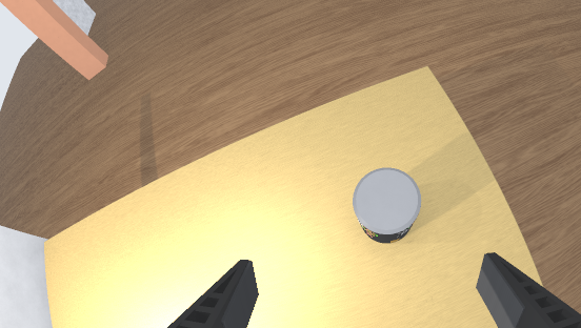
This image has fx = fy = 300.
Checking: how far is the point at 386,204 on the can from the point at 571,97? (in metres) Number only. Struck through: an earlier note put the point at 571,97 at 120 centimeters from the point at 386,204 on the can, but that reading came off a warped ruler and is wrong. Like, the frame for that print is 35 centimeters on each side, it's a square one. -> 1.367
